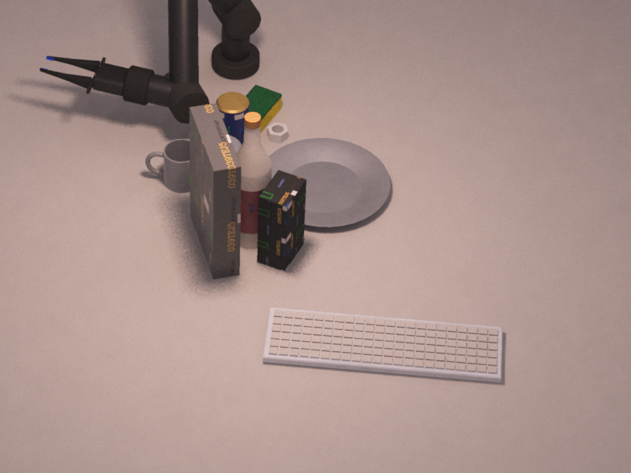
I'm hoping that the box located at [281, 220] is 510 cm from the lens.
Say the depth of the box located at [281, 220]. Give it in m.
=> 3.81 m
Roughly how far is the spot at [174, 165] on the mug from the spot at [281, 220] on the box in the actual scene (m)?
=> 0.31 m
